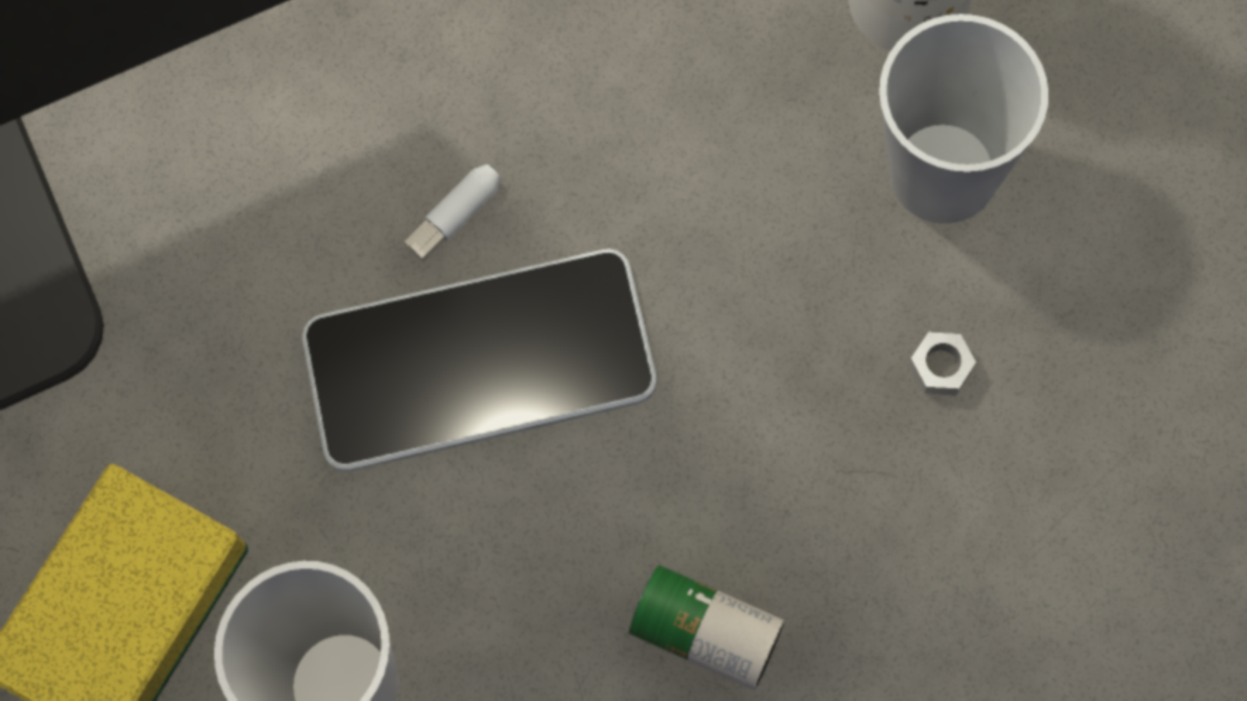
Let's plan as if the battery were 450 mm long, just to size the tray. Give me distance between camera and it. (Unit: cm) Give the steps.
Real size: about 6.2 cm
Edge pixels: (641, 597), (771, 656)
Apparent size = sqrt((771 - 641)^2 + (656 - 597)^2) = 143 px
Focal length: about 2390 px
Distance from the camera = focal length * real size / apparent size = 2390 * 6.2 / 143 = 103.6 cm
